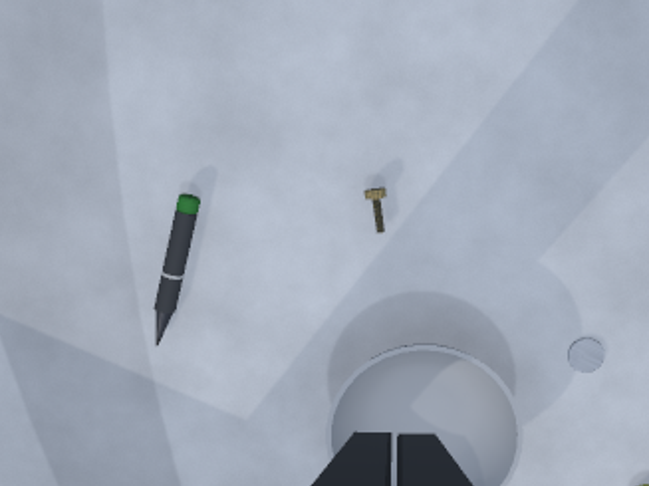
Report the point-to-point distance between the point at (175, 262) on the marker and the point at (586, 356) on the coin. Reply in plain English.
It's about 243 mm.

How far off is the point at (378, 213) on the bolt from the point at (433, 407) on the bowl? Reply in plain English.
Approximately 122 mm.

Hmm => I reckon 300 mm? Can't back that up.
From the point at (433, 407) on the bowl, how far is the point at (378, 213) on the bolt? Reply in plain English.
I get 122 mm.

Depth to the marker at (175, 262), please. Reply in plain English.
Around 384 mm.

